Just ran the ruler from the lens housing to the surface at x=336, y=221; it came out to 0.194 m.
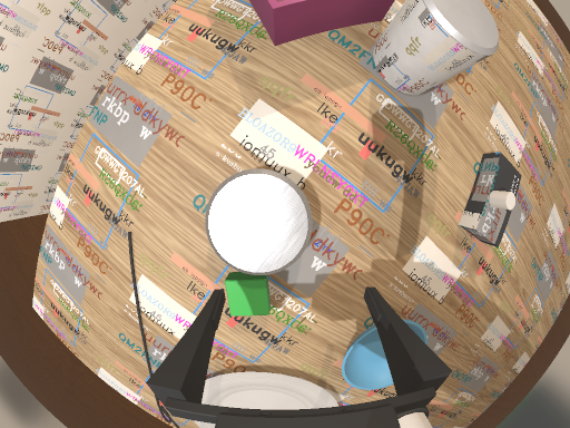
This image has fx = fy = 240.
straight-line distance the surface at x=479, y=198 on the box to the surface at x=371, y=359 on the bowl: 0.192 m
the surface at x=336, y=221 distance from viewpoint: 0.194 m
